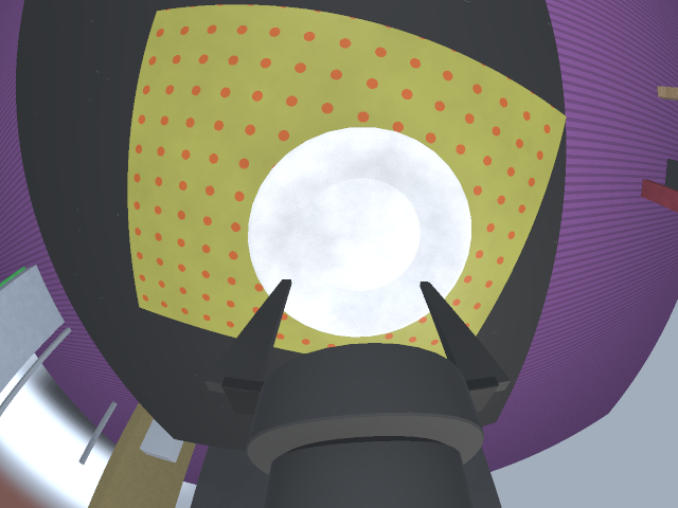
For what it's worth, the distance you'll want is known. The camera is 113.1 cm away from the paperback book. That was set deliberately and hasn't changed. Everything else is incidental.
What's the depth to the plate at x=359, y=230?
20.3 cm
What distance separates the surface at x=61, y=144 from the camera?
16.2 cm
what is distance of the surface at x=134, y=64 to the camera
14.2 cm
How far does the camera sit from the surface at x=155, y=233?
20.6 cm
